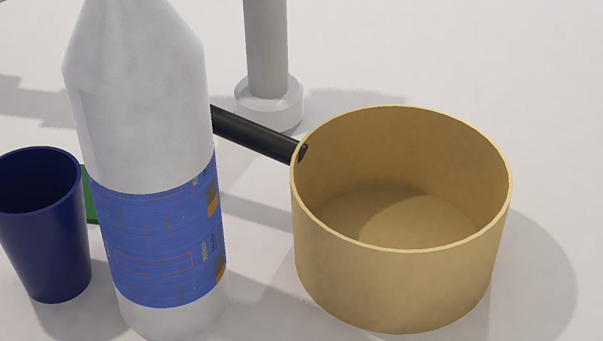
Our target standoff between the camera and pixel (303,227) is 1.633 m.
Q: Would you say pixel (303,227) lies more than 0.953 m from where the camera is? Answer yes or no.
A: No
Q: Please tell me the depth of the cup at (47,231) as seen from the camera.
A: 0.607 m
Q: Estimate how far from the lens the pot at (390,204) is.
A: 0.744 m
